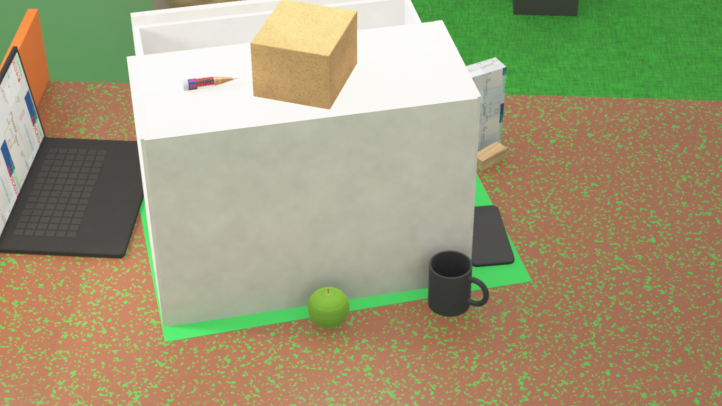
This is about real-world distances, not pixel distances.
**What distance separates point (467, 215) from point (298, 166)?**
They're about 0.31 m apart.

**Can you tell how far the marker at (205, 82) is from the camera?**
I'd estimate 2.17 m.

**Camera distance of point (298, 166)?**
2.17 m from the camera.

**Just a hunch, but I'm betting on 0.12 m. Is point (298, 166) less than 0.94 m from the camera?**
nope

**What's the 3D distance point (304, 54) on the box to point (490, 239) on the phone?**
roughly 0.57 m

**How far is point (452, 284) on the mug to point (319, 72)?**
That's roughly 0.43 m.

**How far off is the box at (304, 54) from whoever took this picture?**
2.09 m, roughly.

